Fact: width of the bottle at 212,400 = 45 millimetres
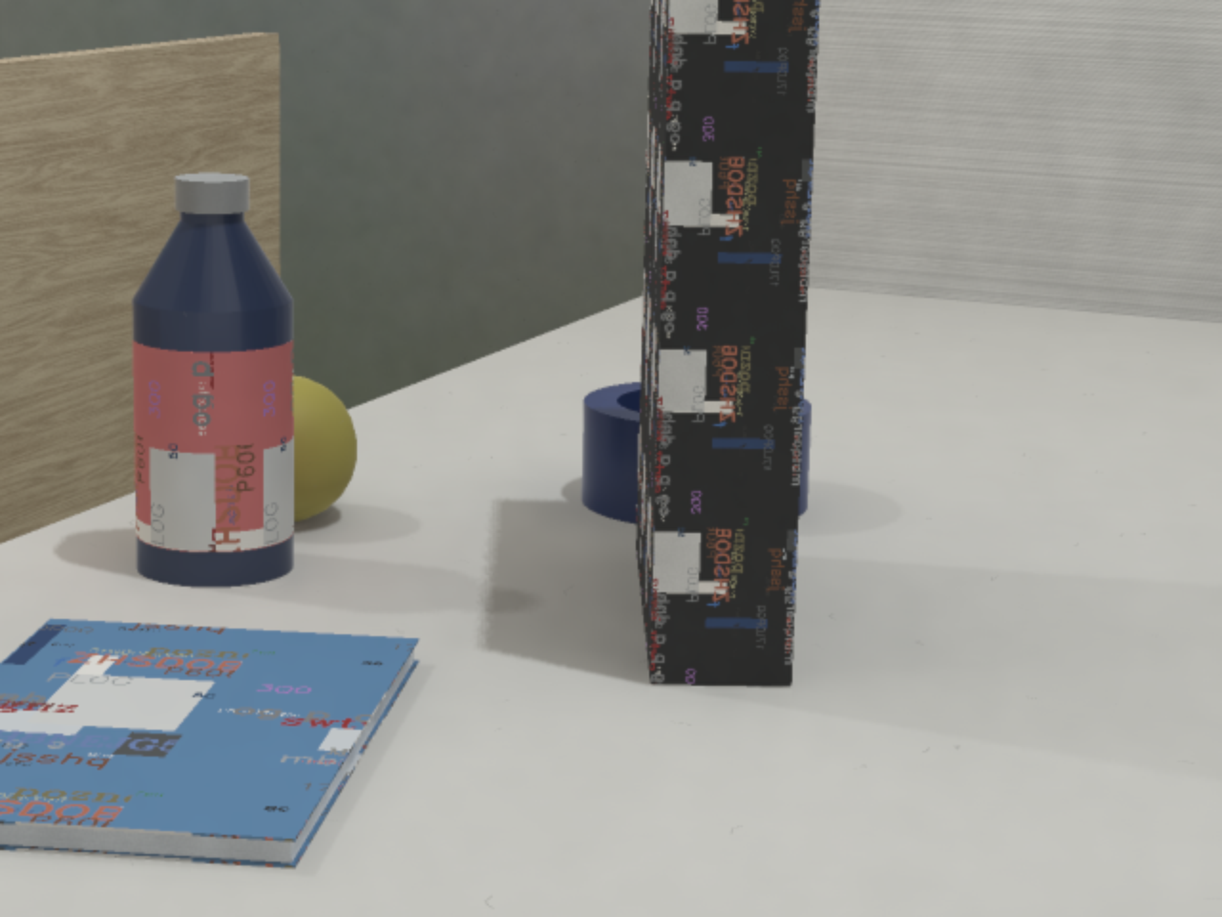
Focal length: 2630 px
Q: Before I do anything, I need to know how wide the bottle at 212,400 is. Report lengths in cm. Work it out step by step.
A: Actual size ≈ 4.5 cm (from the question)
Answer: 4.5 cm
